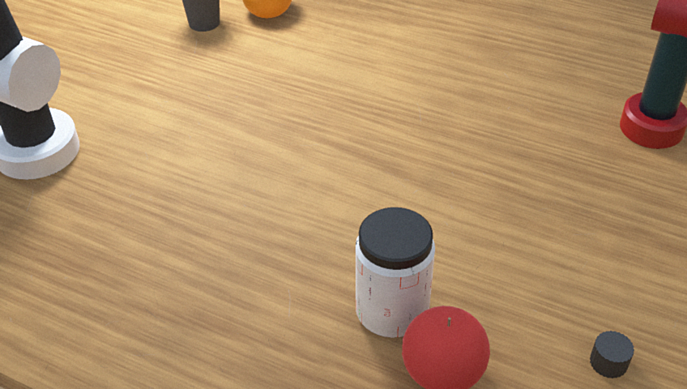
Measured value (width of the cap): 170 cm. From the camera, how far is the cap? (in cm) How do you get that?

170 cm can't be right, so I'll go by the picture.
Actual span ≈ 3.4 cm
Edge pixels: (593, 348), (630, 360)
Apparent span = √((630 - 593)² + (360 - 348)²) = 39 px
Focal length ≈ 840 px
Depth = focal length × actual span / apparent span = 840 × 3.4 / 39 = 73.2 cm
